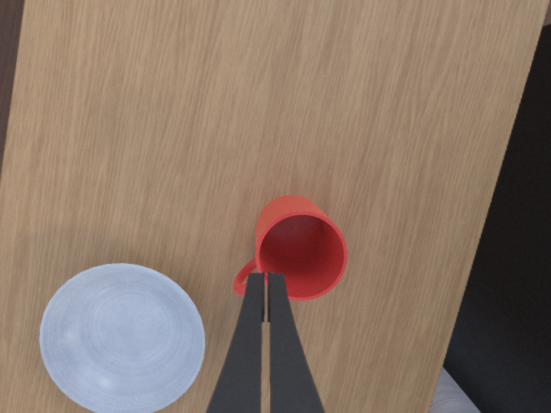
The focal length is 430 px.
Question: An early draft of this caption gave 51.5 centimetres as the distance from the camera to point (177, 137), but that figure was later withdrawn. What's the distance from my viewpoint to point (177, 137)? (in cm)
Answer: Somewhere near 46.2 cm.

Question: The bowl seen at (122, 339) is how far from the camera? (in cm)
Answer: Estimated at 48.8 cm.

